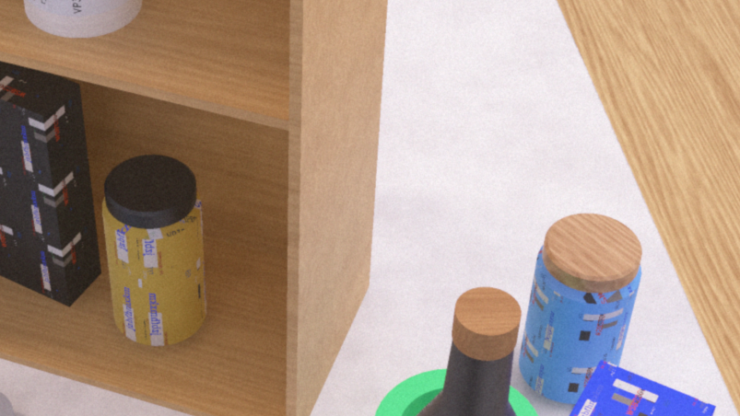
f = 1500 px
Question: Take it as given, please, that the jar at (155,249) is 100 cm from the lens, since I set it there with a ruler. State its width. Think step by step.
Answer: Distance ≈ 100.0 cm, as given
Opposite edges: (107, 252), (203, 247)
Size in pixels = √((203 − 107)² + (252 − 247)²) = 96 px
Real size = distance × size in pixels ÷ focal length = 100.0 × 96 ÷ 1500 = 6.4 cm
